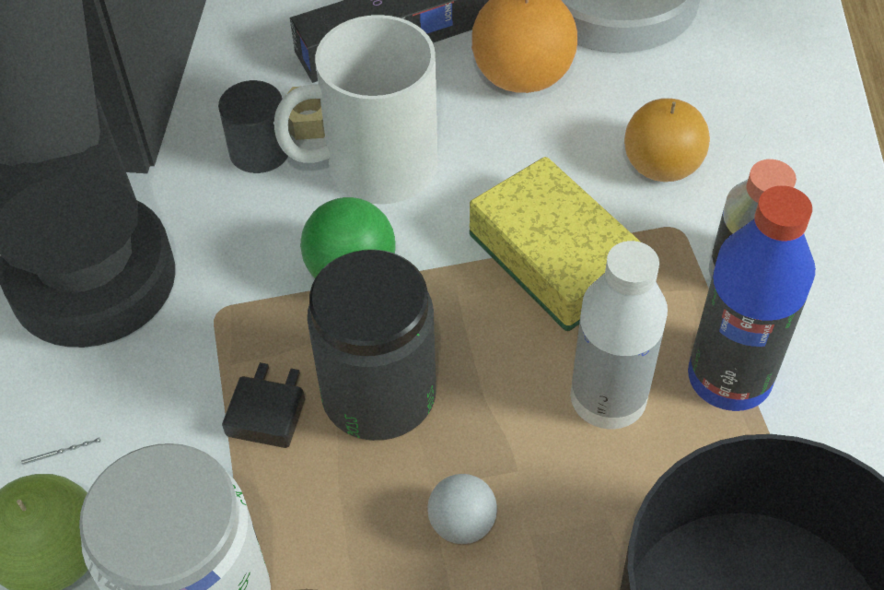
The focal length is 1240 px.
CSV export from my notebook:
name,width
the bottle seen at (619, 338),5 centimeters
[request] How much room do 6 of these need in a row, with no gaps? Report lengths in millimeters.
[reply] 300 mm
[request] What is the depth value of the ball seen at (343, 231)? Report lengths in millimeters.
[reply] Approx. 845 mm
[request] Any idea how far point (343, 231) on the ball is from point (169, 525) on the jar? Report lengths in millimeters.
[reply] Approx. 263 mm
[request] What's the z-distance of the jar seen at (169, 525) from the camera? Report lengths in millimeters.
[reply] Approx. 653 mm
